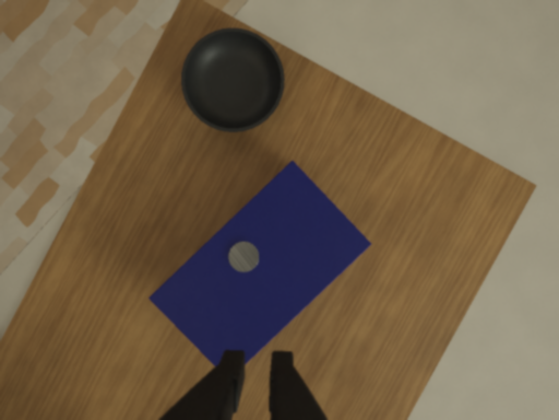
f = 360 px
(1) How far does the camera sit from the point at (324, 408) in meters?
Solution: 0.32
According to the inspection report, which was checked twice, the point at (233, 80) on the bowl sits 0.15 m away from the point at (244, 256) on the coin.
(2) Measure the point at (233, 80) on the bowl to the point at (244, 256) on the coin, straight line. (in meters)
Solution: 0.15
